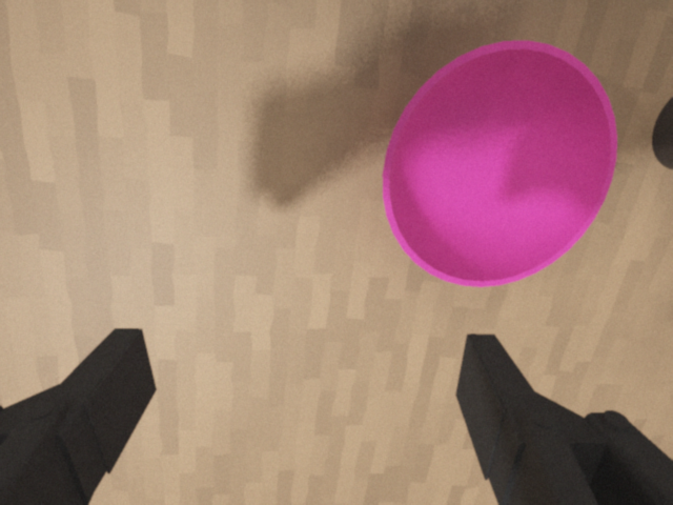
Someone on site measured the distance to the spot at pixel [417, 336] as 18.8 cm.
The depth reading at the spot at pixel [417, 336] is 18.8 cm.
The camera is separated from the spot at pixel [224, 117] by 14.5 cm.
